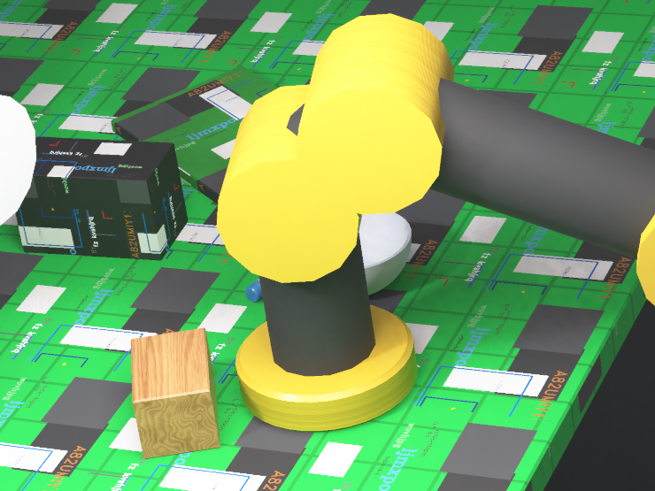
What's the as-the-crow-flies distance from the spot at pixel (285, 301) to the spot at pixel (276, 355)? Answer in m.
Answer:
Taking depth into account, the spot at pixel (285, 301) and the spot at pixel (276, 355) are 0.06 meters apart.
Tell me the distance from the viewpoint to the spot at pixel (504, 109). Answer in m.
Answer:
The range from the camera to the spot at pixel (504, 109) is 2.22 meters.
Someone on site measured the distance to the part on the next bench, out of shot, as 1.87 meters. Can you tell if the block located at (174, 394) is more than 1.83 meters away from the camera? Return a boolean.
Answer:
True
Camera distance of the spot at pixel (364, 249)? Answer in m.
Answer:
Seen from the camera, the spot at pixel (364, 249) lies at a depth of 2.52 meters.
